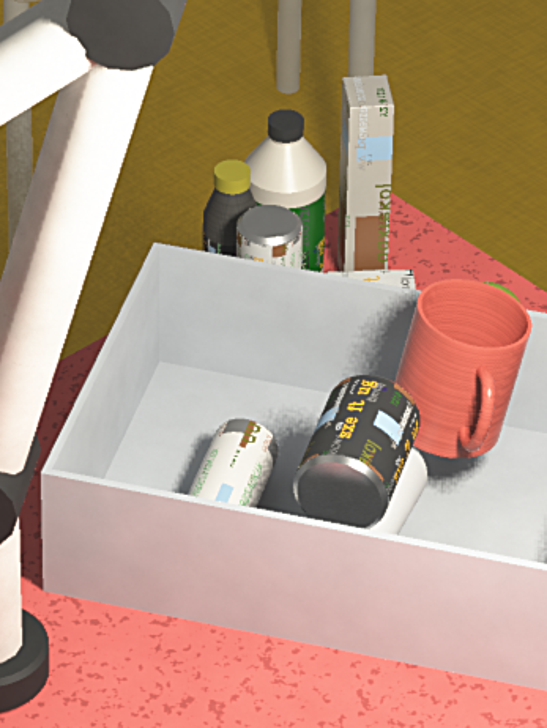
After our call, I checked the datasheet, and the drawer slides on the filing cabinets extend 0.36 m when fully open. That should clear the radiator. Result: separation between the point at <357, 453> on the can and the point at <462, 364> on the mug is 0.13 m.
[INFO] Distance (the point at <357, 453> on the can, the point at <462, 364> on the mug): 0.13 m
